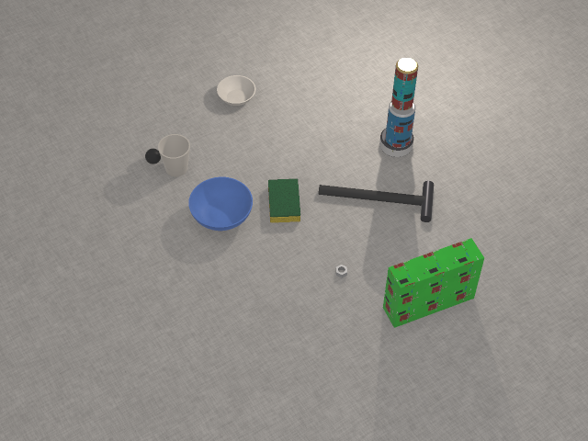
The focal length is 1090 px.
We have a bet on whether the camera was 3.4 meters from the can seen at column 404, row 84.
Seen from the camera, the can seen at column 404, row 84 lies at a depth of 2.58 meters.
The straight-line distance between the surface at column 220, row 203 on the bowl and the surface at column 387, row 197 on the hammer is 0.41 meters.
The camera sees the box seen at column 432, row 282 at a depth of 2.38 meters.
